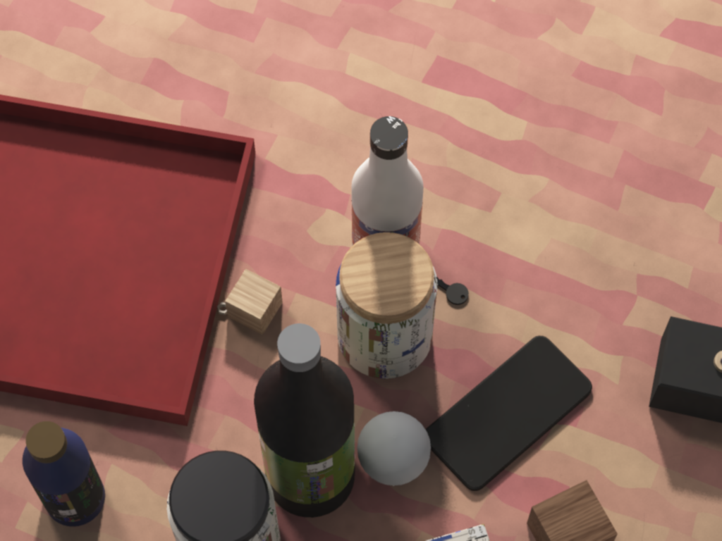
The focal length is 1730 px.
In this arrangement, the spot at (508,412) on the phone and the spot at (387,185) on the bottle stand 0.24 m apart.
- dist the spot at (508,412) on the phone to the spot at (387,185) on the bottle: 0.24 m
